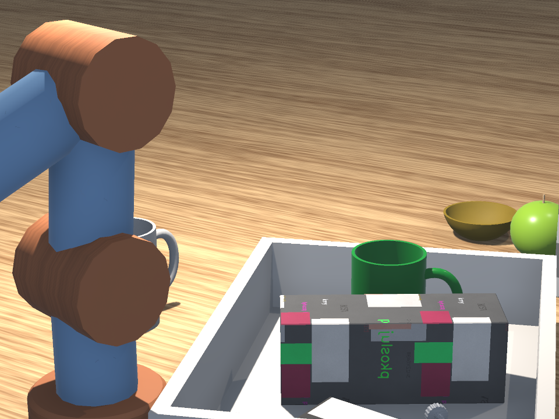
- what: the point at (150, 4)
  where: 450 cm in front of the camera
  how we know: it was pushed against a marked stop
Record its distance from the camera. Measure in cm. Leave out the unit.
450
